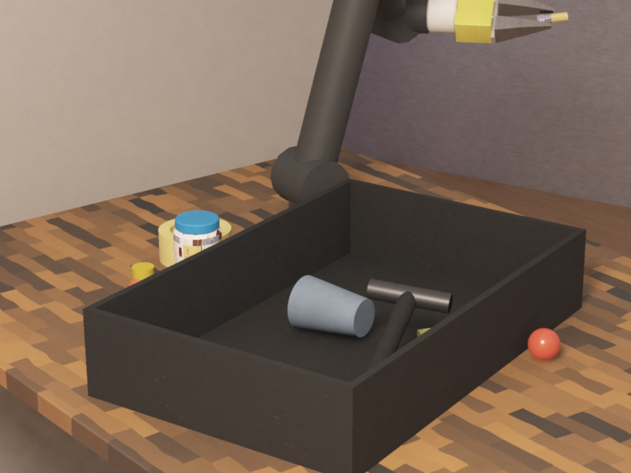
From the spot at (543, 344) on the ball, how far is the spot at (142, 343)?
roughly 0.53 m

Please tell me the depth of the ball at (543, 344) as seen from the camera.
roughly 2.1 m

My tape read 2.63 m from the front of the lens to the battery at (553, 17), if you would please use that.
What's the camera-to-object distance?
2.63 m

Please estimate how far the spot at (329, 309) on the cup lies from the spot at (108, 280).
roughly 0.41 m

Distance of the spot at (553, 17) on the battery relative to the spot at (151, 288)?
roughly 0.92 m

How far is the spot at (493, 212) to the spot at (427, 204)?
roughly 0.11 m

